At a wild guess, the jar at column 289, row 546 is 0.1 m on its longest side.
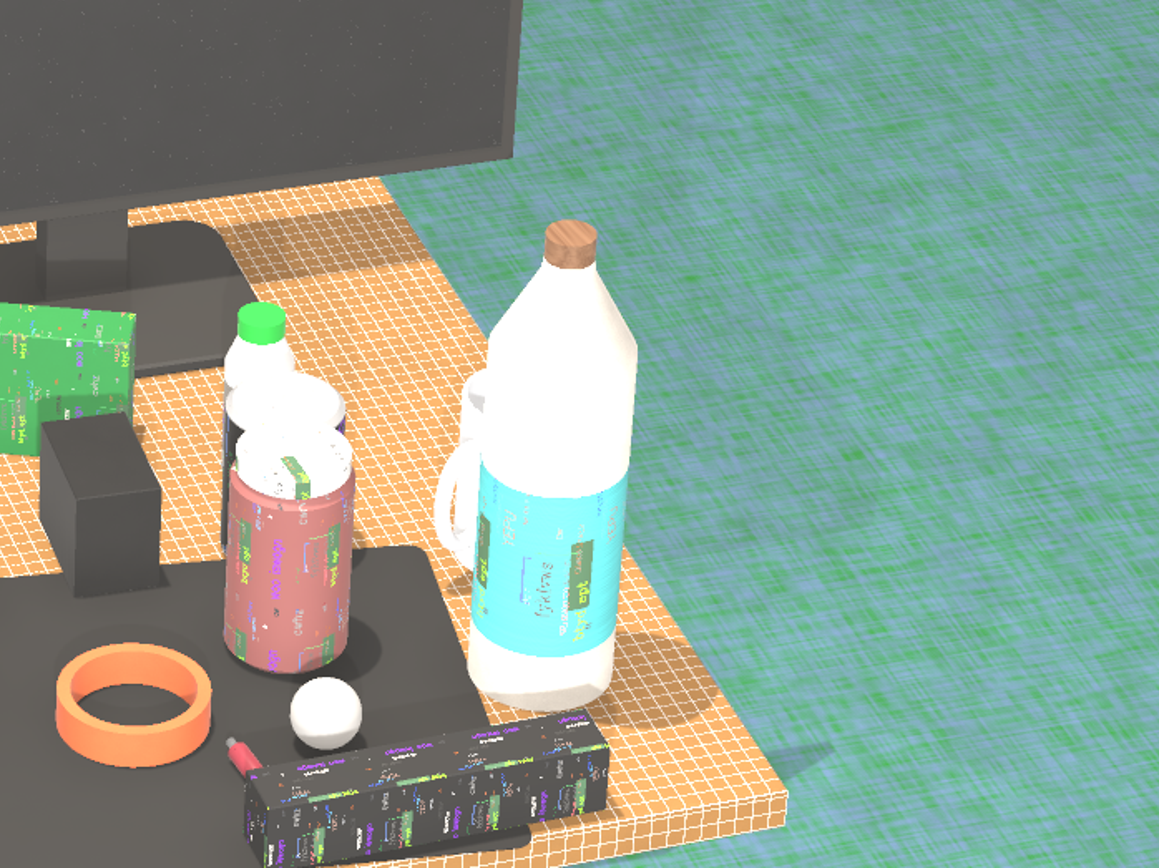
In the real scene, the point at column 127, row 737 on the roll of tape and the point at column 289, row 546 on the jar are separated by 0.15 m, point to point.
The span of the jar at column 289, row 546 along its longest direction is 0.16 m.
